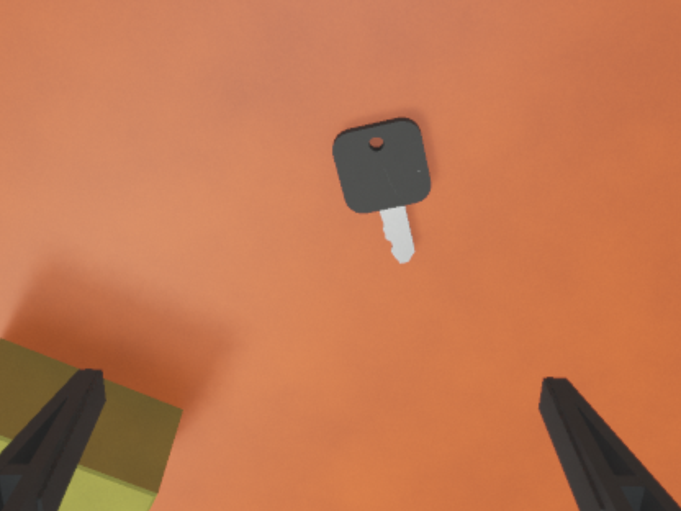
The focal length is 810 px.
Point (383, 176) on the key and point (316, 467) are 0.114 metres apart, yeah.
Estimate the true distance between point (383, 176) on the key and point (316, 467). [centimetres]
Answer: 11.4 centimetres
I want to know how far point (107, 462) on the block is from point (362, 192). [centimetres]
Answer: 11 centimetres
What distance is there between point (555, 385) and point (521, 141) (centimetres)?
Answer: 9.9 centimetres
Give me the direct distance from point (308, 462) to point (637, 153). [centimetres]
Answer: 14.8 centimetres
